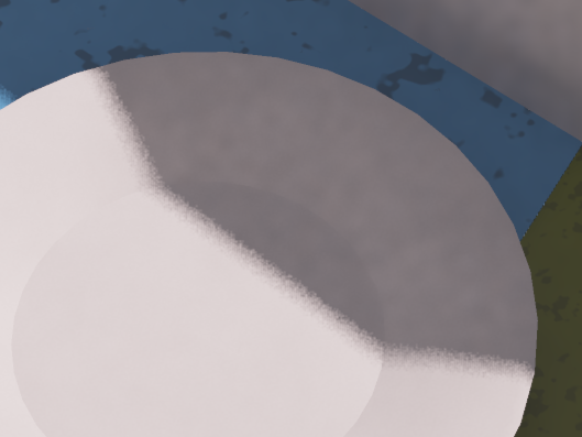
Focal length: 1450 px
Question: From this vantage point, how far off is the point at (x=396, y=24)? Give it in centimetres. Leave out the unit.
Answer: 47.4

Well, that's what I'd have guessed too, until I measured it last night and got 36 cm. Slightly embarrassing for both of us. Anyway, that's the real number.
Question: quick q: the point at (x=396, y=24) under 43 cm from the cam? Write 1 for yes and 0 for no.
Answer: 1

